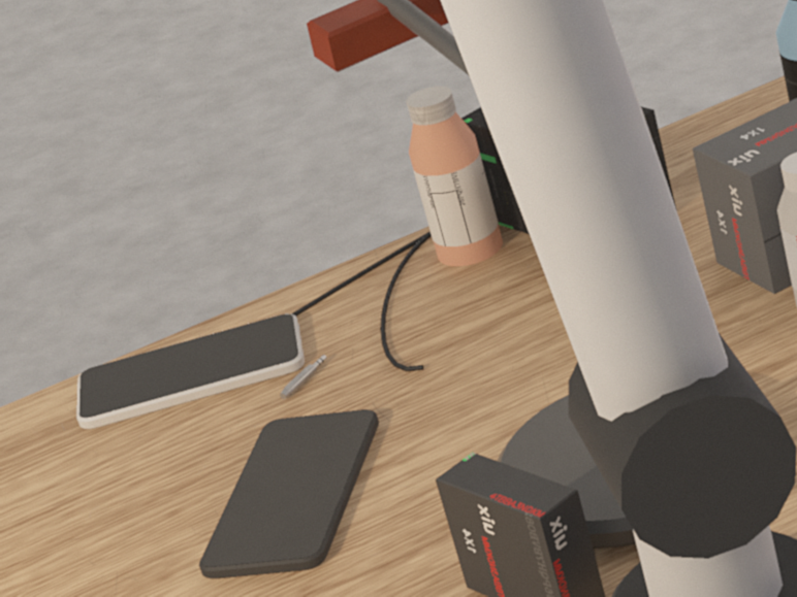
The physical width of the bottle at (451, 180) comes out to 4.3 cm.
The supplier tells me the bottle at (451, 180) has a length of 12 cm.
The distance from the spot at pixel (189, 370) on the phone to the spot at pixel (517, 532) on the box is 39.2 cm.
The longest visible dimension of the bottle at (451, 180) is 12 cm.
